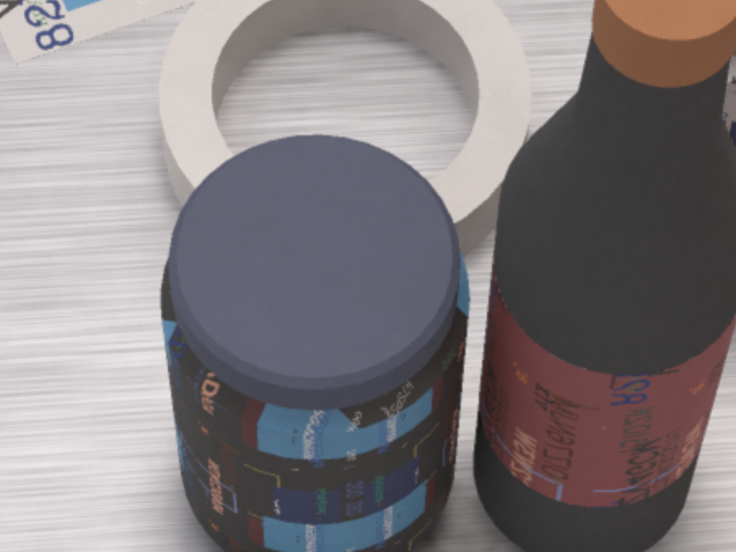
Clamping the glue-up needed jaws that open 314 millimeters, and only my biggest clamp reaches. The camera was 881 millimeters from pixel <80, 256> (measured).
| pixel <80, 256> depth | 881 millimeters |
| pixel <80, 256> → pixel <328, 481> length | 165 millimeters |
